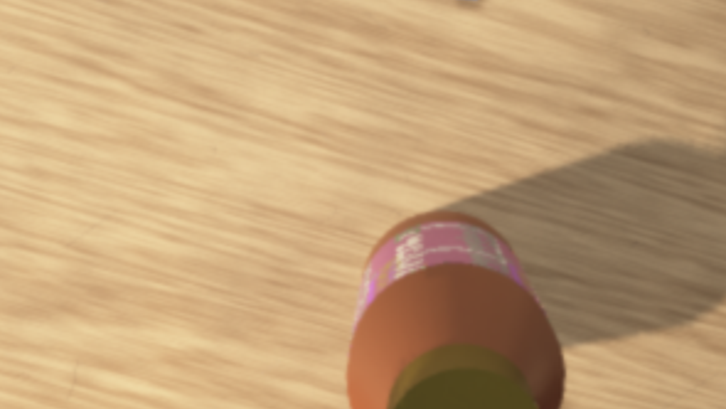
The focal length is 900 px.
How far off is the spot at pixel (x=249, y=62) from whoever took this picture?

10.1 inches

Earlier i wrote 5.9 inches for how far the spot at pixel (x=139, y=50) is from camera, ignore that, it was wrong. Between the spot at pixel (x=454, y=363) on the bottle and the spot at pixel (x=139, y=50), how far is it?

5.5 inches

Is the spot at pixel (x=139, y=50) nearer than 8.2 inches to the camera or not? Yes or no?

no

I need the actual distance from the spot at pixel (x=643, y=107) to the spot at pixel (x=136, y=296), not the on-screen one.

6.2 inches

